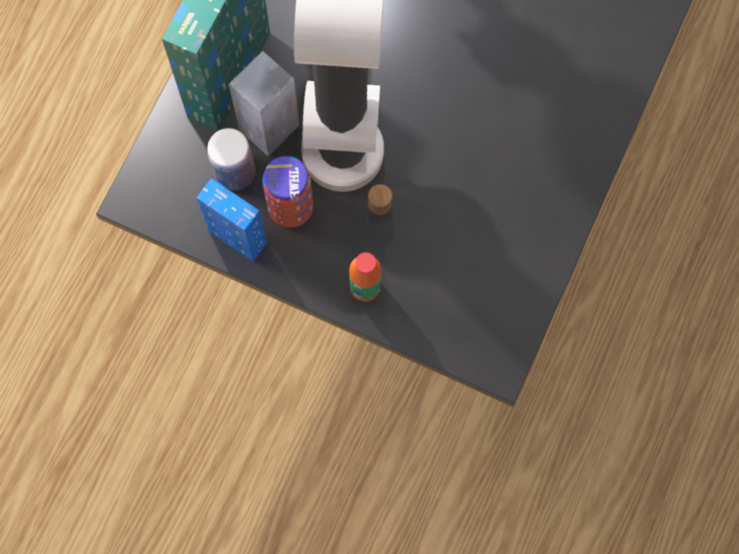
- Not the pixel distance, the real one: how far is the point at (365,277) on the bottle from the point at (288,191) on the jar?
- Roughly 17 cm.
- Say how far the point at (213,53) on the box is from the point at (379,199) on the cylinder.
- Roughly 36 cm.
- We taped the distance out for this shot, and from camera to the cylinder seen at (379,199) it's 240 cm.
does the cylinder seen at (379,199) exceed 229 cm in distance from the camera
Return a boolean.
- true
